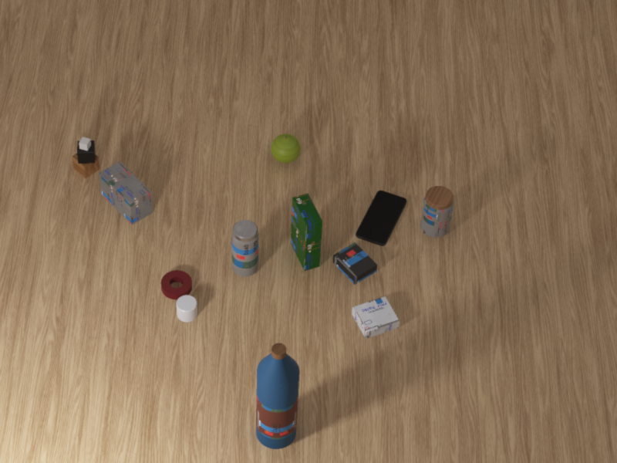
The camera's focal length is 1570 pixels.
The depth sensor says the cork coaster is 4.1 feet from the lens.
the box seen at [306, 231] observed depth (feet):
11.8
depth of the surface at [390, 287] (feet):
12.1
